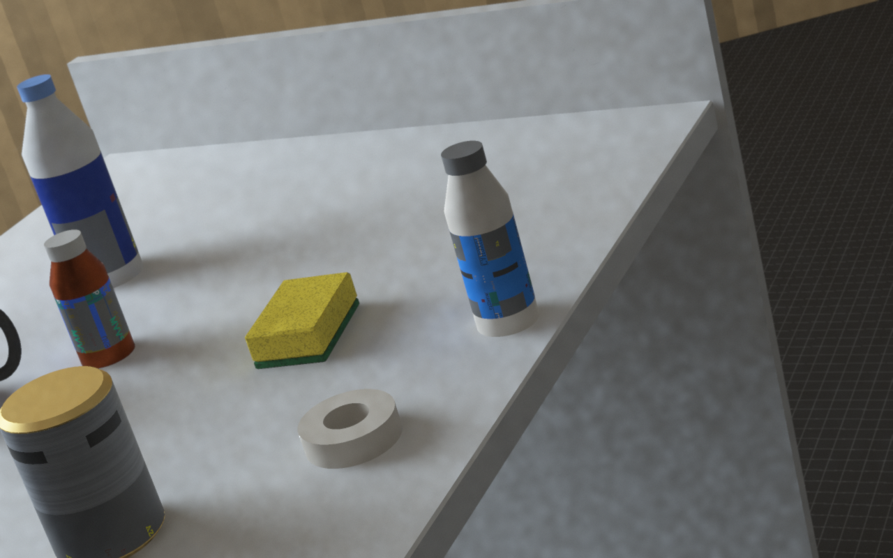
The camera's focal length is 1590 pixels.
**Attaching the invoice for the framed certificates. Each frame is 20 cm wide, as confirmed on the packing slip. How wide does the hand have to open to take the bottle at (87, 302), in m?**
Probably around 0.045 metres.

